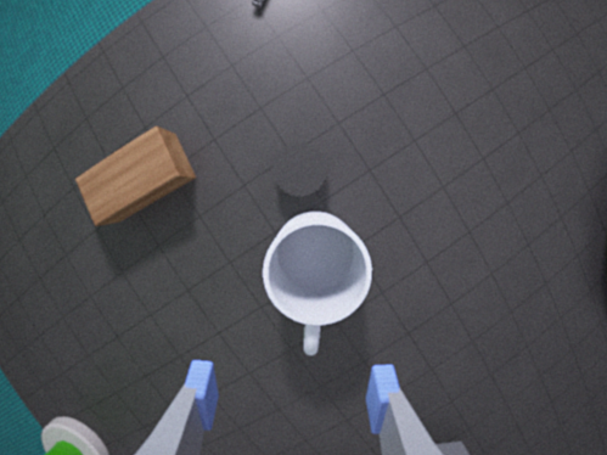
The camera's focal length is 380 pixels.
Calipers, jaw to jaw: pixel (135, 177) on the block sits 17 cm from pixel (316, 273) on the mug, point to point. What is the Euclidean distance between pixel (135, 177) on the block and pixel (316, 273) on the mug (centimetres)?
17
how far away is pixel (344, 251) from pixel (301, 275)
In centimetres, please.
4.3
